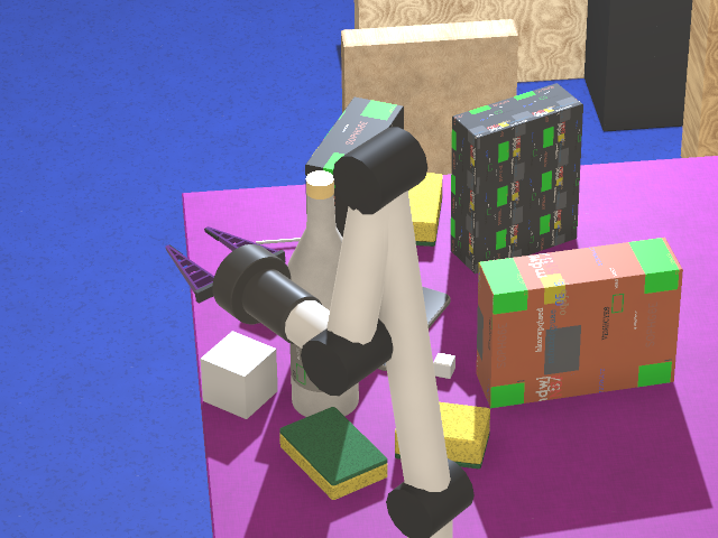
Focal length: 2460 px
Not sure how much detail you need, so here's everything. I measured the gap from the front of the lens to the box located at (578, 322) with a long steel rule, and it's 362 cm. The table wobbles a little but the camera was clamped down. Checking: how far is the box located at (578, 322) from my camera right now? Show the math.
Depth = 362.0 cm (as stated)
Answer: 362.0 cm
